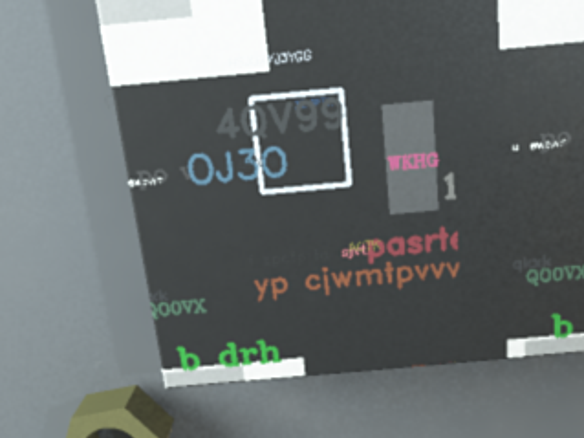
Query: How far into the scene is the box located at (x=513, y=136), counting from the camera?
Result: 6.5 inches.
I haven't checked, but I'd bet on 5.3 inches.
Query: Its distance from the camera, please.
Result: 6.5 inches.
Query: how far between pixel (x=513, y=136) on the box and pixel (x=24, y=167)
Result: 4.8 inches.
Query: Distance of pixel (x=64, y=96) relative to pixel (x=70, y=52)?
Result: 0.4 inches.
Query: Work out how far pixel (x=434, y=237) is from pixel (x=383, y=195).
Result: 0.6 inches.
